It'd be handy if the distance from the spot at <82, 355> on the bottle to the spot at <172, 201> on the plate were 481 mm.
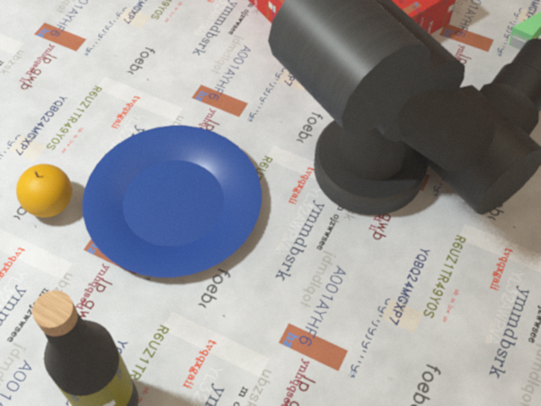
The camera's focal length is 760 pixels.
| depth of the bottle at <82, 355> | 608 mm |
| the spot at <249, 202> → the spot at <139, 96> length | 221 mm |
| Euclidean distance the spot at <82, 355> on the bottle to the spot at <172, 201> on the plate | 301 mm |
